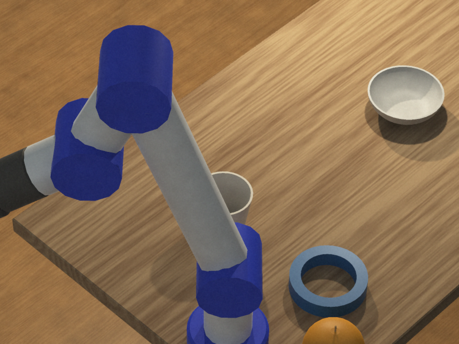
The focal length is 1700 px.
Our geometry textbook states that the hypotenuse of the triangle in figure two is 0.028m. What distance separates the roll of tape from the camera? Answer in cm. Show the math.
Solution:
Physical span ≈ 10.5 cm
Edges: (289, 278), (367, 284)
Apparent span = sqrt((367 - 289)^2 + (284 - 278)^2) = 78 px
Depth = focal length * physical span / apparent span = 1700 * 10.5 / 78 = 228.8 cm
